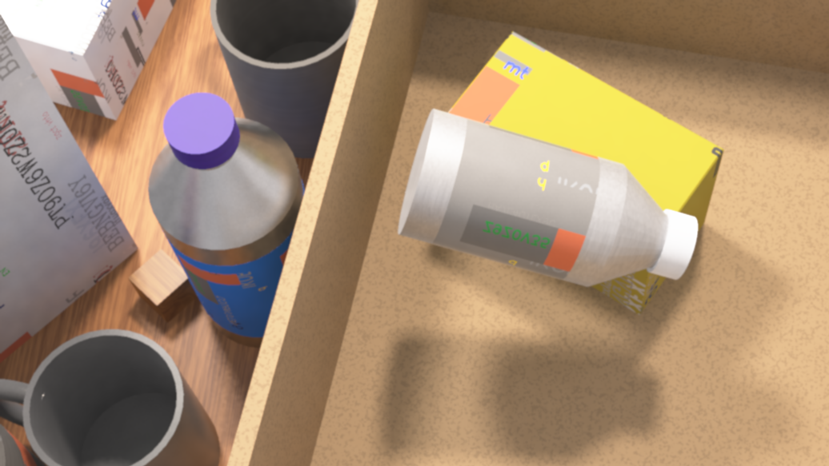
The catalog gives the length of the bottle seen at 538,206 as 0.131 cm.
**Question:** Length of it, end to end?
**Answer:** Roughly 0.131 metres. The 0.131 cm figure must have the wrong number or unit.

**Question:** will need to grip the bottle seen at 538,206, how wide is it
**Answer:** 0.057 metres.

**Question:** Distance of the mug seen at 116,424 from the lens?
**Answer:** 0.703 metres.

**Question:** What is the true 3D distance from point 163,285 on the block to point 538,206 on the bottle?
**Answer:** 0.225 metres.

